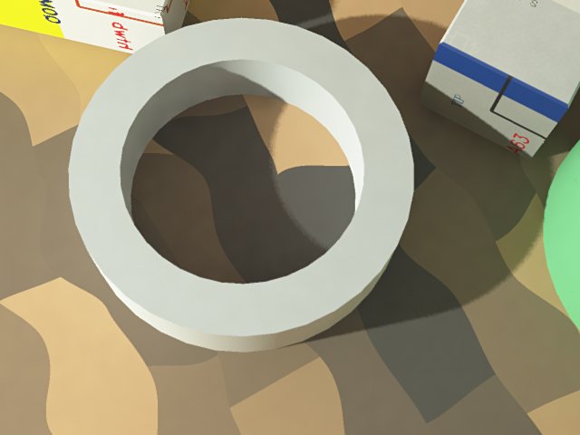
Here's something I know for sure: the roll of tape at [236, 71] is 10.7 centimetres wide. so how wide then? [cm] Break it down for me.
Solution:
Physical size = 10.7 cm (as stated)
So the width is 10.7 cm.
